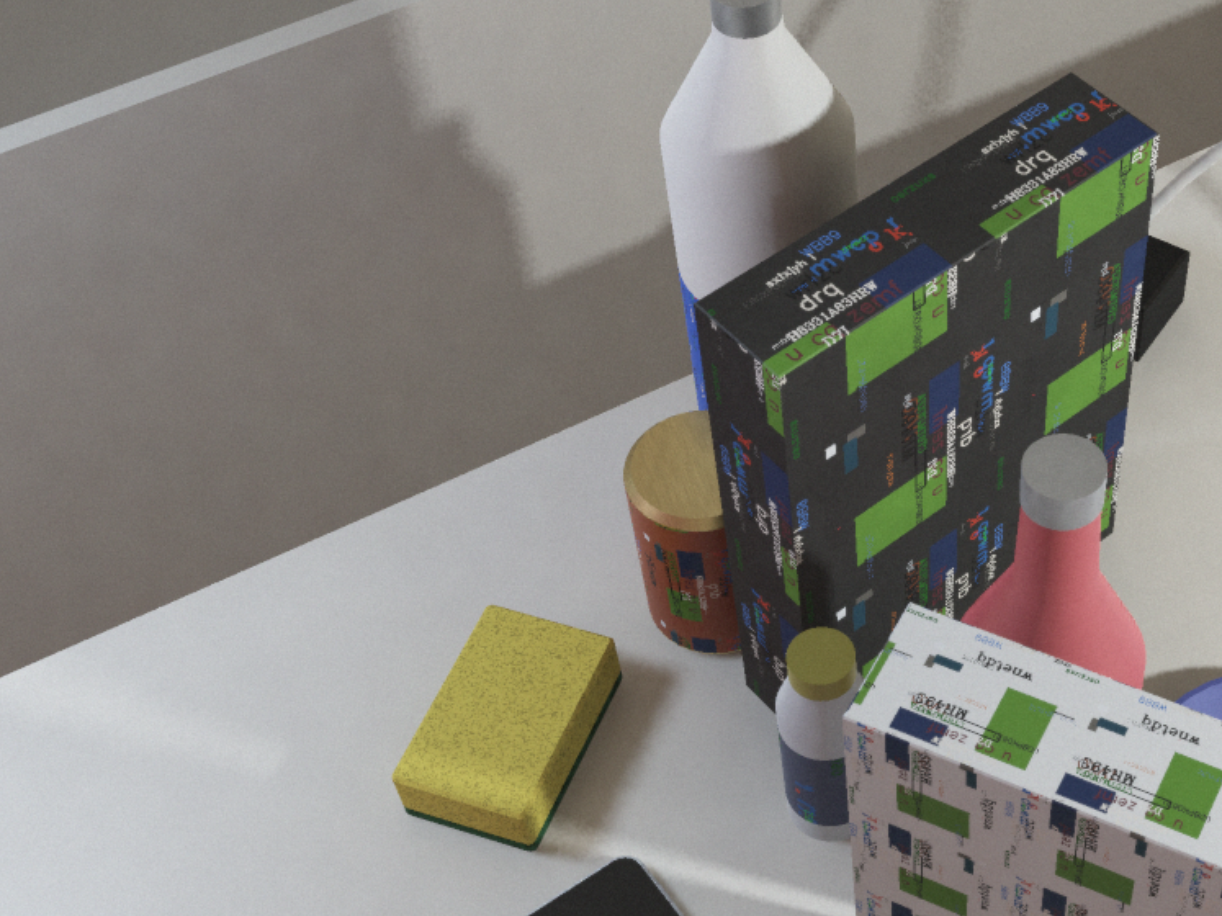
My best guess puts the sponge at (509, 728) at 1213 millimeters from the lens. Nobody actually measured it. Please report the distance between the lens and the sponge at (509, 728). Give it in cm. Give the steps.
Real size ≈ 11.2 cm
Edges: (456, 828), (558, 623)
Size in pixels = √((558 − 456)² + (828 − 623)²) = 229 px
Focal length ≈ 2010 px
Depth = focal length × real size / size in pixels = 2010 × 11.2 / 229 = 98.3 cm
